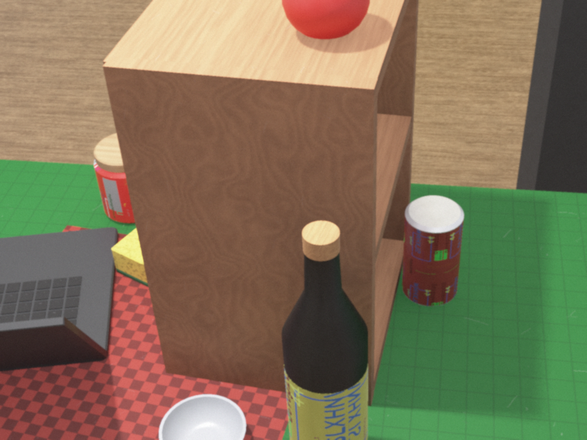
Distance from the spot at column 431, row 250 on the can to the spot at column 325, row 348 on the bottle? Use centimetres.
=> 29.3
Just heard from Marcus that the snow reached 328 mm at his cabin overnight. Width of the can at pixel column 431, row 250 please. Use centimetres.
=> 6.4
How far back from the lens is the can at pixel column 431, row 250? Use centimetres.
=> 100.3
